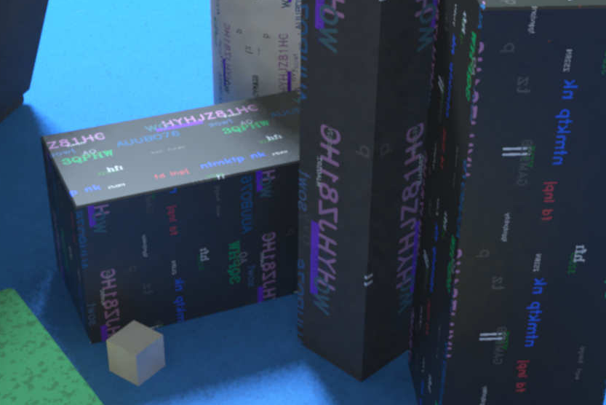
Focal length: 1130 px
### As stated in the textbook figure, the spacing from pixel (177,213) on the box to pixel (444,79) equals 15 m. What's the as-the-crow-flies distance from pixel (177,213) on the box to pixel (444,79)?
It looks closer to 14.9 cm, so I'd double-check that 15 m.

